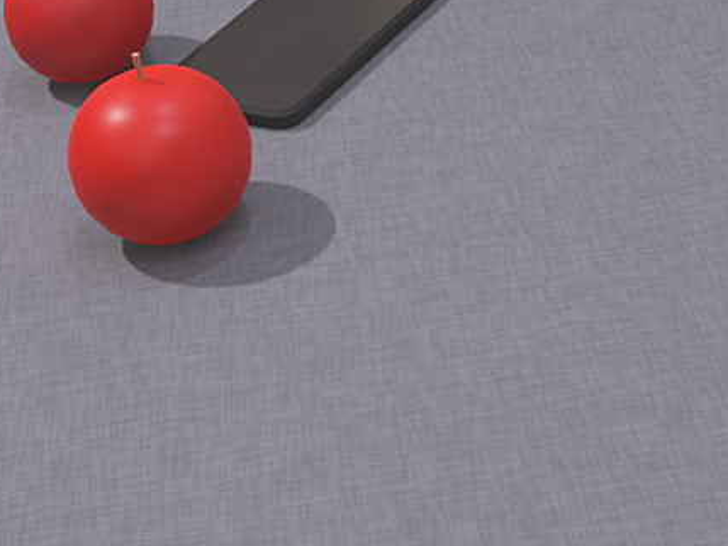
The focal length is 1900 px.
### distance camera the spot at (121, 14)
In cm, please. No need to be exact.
Roughly 75 centimetres

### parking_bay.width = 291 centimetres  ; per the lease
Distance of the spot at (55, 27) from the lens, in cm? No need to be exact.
Roughly 75 centimetres

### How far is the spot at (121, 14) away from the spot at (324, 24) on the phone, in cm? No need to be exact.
Roughly 8 centimetres

